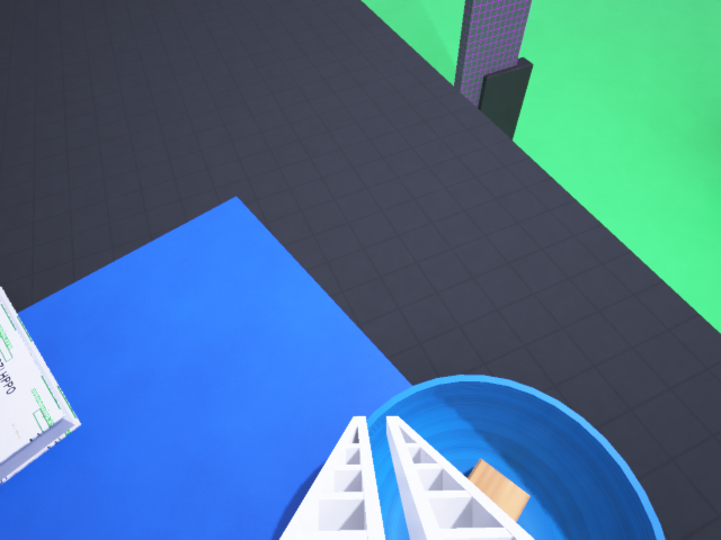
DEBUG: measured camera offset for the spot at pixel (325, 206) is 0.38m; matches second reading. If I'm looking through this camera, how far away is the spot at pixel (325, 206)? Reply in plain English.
That's 0.38m.
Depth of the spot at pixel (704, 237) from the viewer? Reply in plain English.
1.628m from the camera.
